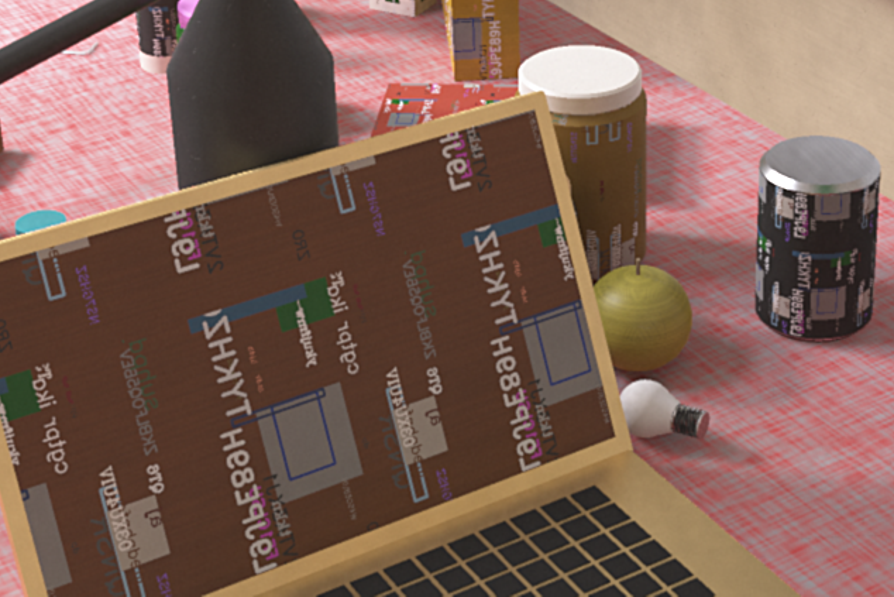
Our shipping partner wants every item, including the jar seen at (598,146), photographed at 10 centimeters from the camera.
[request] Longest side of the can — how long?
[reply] I'd put the can at 13 centimeters.
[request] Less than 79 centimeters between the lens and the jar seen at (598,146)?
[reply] No
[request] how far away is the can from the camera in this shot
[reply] Maybe 125 centimeters.
